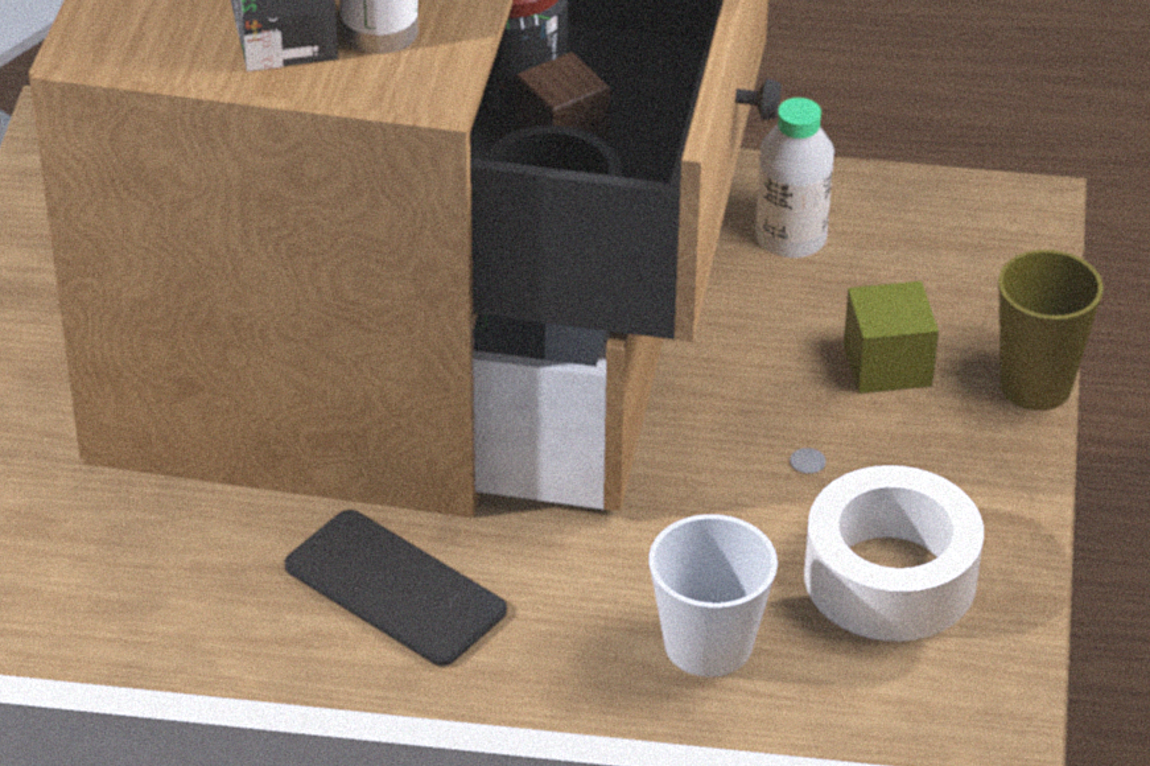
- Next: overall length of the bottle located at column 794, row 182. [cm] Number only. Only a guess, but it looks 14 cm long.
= 12
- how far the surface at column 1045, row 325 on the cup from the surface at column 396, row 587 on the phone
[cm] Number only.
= 48
